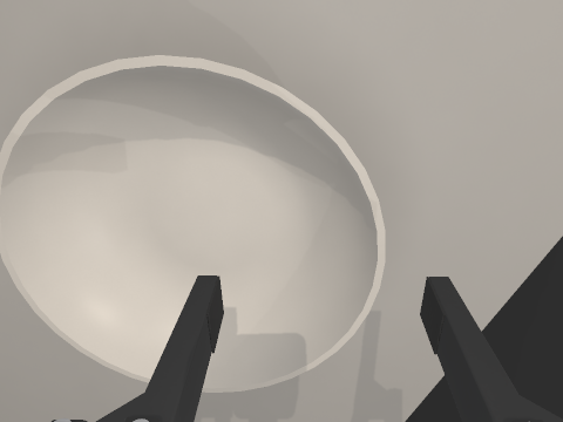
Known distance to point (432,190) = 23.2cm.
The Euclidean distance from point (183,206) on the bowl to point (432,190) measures 14.6cm.
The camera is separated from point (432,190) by 23.2cm.
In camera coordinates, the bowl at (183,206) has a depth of 24.1cm.
